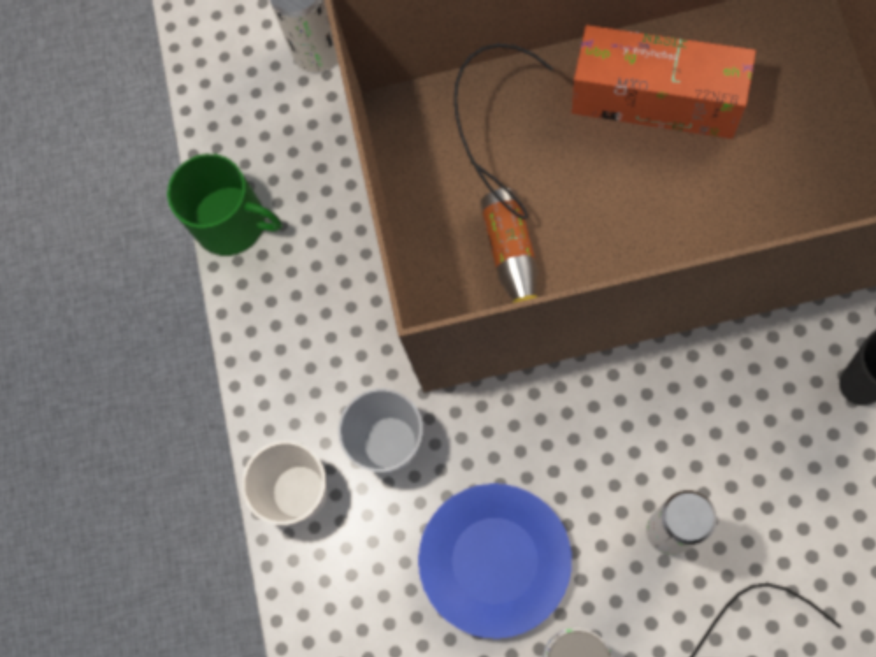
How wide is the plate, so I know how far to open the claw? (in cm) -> 16.6 cm
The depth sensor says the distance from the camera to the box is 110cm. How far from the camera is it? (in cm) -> 110 cm
